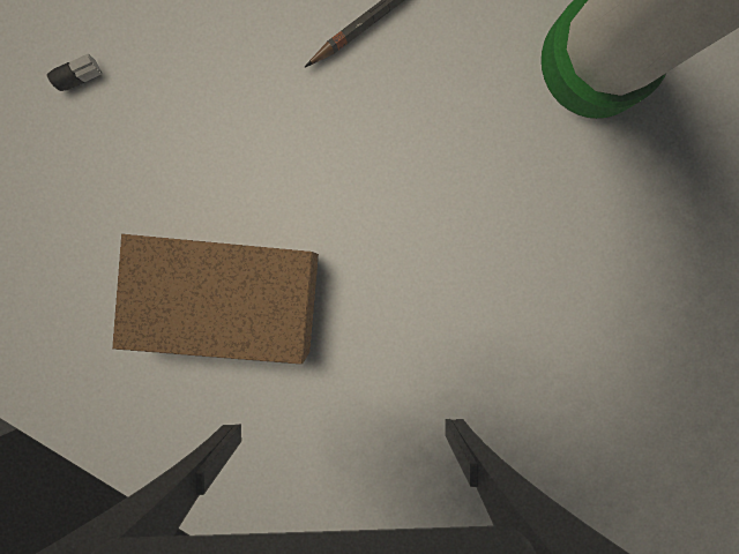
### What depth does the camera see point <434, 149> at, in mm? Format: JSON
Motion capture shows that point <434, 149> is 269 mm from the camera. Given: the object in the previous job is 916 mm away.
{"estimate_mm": 269}

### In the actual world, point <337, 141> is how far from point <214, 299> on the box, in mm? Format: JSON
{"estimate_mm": 155}

